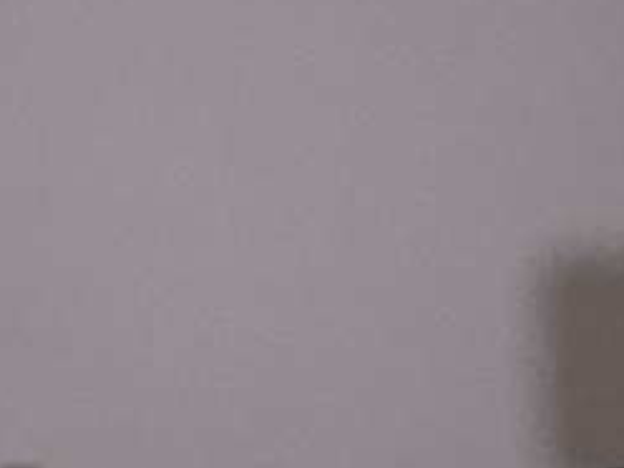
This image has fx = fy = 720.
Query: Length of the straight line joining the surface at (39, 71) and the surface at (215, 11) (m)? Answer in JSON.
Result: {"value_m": 0.027}
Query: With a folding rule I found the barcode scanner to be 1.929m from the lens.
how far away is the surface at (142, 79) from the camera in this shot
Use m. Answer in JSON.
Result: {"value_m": 0.102}
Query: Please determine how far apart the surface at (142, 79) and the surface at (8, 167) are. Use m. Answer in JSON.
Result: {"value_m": 0.024}
